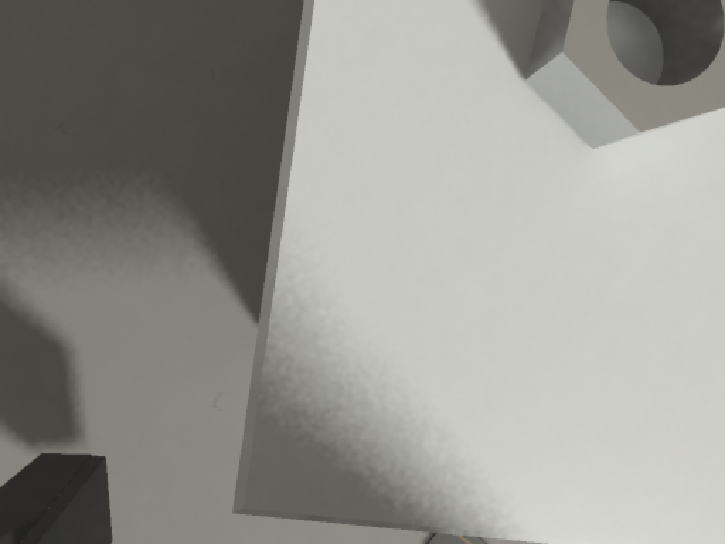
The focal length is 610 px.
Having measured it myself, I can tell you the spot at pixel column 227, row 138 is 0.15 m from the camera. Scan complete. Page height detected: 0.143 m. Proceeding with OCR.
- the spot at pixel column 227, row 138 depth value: 0.15 m.
